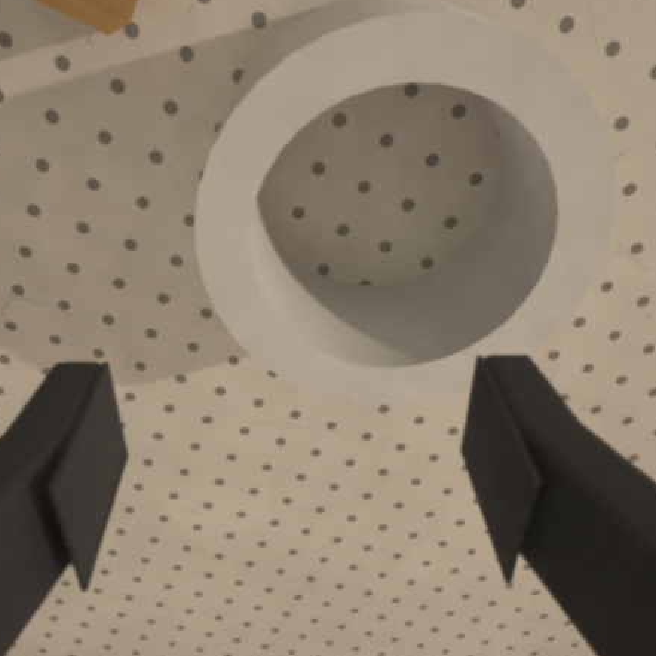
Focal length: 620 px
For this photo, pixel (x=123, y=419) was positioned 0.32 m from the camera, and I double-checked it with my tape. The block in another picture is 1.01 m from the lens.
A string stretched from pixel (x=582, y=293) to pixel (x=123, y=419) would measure 0.23 m.
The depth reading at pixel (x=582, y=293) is 0.22 m.
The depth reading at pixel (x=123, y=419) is 0.32 m.
